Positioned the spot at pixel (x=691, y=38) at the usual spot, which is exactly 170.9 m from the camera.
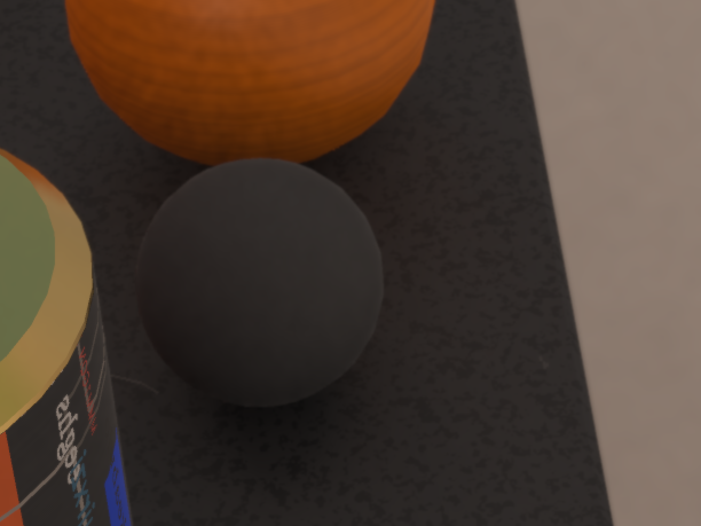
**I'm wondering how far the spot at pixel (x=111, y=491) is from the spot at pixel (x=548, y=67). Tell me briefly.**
Estimated: 138.2 cm.

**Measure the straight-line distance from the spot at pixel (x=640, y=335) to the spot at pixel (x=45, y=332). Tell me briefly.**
119.8 cm

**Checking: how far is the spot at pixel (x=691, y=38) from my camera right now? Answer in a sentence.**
It looks closer to 170.9 cm, so I'd double-check that 170.9 m.

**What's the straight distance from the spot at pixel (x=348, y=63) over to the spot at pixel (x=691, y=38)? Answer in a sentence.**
My estimate is 126.5 cm.

